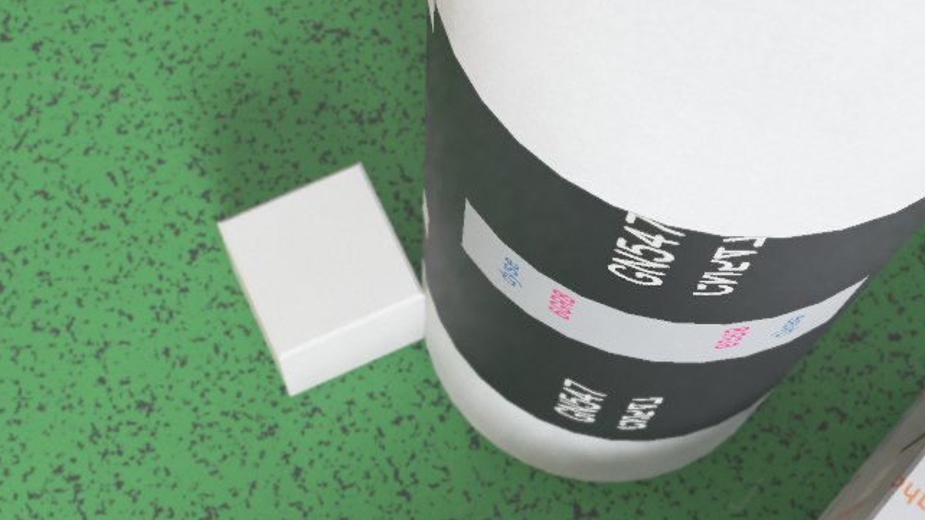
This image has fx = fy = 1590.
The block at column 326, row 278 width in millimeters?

31 mm.

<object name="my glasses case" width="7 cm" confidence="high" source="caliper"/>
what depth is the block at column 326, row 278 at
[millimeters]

305 mm.

